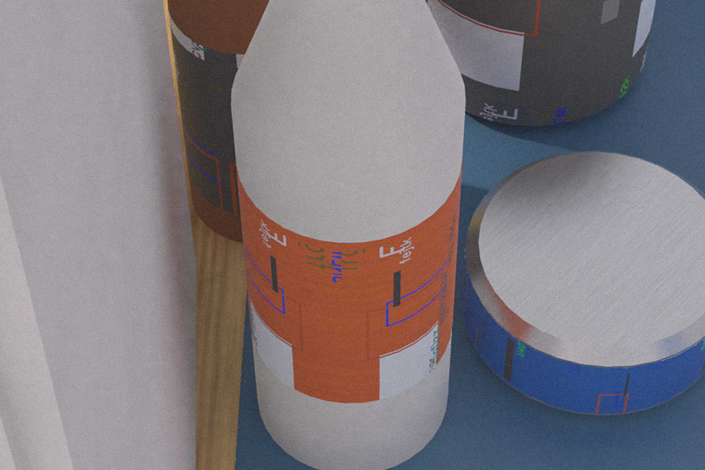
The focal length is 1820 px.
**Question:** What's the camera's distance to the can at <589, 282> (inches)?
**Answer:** 21.9 inches.

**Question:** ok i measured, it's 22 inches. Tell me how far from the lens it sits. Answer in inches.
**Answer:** 22 inches.

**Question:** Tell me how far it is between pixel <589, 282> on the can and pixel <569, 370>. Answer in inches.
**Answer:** 1.1 inches.

